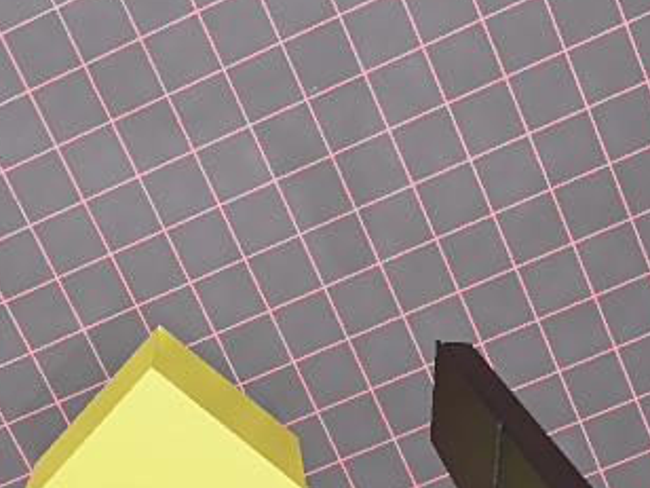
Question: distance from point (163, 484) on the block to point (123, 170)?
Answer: 7 cm.

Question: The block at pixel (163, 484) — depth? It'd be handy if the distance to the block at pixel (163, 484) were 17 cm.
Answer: 18 cm.

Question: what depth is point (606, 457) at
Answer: 22 cm.

